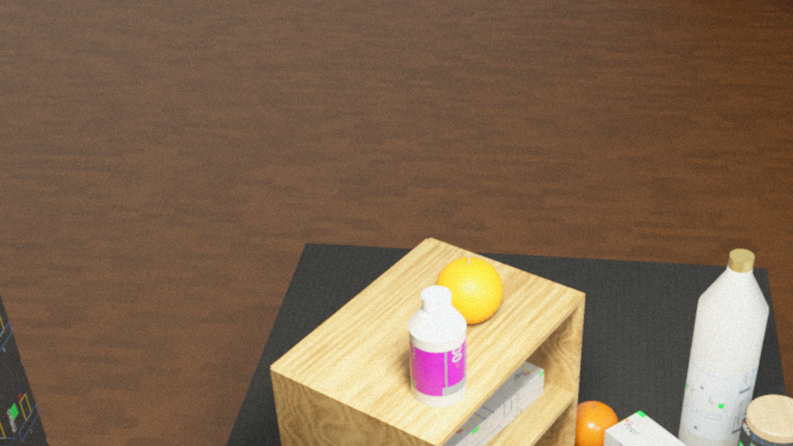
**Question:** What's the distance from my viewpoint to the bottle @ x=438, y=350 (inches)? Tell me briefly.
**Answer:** Measured from the camera, the bottle @ x=438, y=350 is 45.9 in away.

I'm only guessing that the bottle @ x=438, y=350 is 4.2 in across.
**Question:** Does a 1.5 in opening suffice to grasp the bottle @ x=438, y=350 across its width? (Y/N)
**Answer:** N

